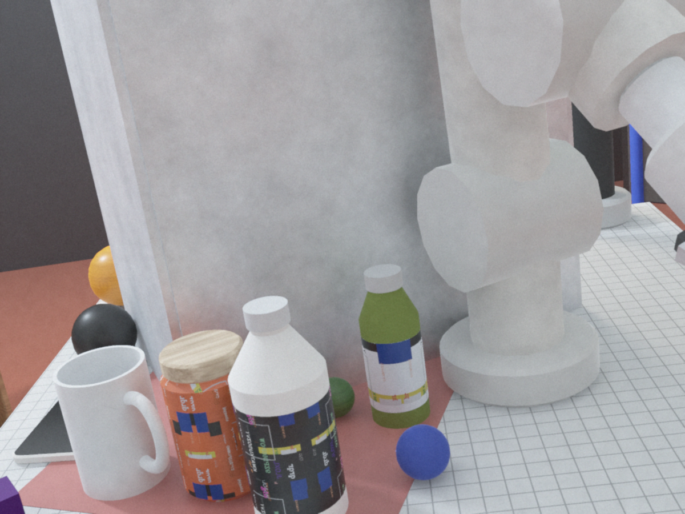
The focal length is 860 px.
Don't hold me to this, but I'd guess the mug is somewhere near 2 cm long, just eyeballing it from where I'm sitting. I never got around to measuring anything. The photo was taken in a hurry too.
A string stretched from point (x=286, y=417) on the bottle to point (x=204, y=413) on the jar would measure 8 cm.
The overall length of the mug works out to 12 cm.
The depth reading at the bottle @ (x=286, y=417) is 56 cm.
